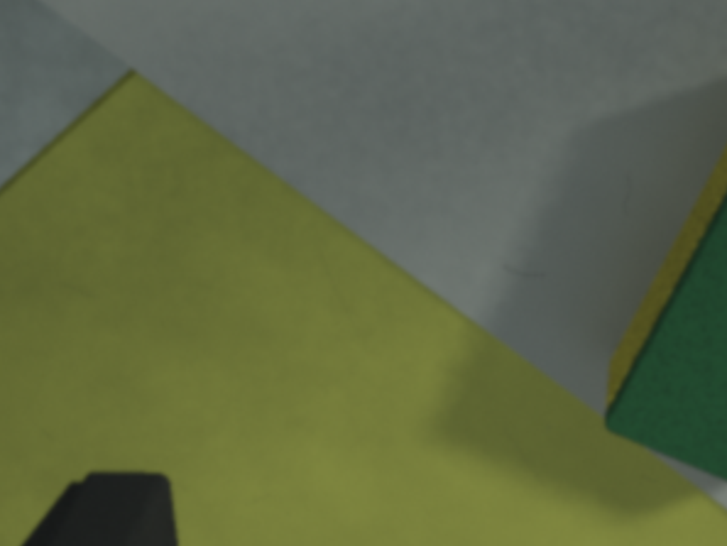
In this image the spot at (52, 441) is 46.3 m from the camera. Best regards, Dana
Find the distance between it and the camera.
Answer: I think there's been a mix-up: it looks like 46.3 cm, not 46.3 m.
